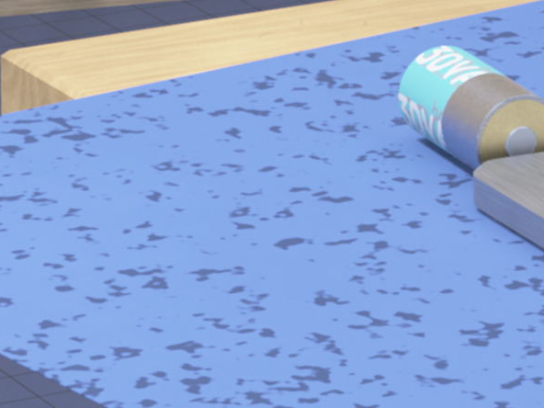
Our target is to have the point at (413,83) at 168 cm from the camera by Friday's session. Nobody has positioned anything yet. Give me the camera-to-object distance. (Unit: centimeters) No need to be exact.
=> 139
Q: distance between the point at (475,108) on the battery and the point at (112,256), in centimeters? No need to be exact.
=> 11
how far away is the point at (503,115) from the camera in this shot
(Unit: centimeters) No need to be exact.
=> 135
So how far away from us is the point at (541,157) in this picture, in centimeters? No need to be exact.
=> 135
